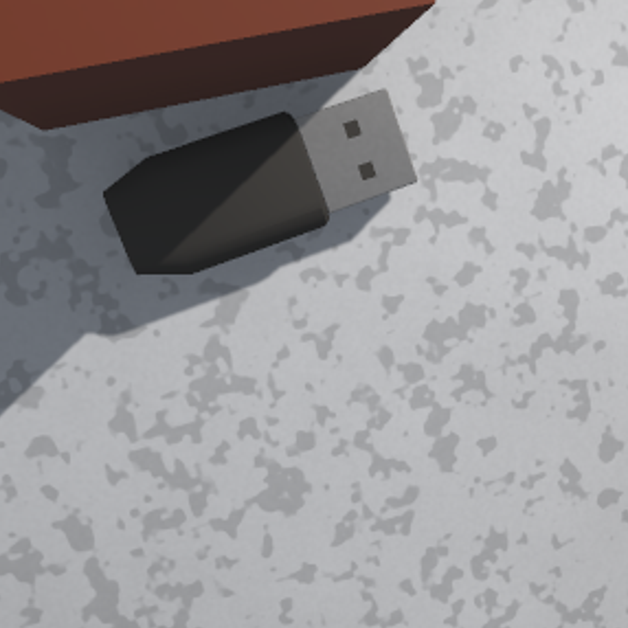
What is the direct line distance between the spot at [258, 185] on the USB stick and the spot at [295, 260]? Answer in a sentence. It's about 13 millimetres.
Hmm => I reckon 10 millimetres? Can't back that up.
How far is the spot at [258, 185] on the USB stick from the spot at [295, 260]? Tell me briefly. Looks like 13 millimetres.
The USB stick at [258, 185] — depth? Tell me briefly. Close to 111 millimetres.
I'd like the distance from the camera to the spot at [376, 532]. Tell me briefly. Estimated at 125 millimetres.
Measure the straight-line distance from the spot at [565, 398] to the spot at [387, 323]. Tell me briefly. 28 millimetres or so.
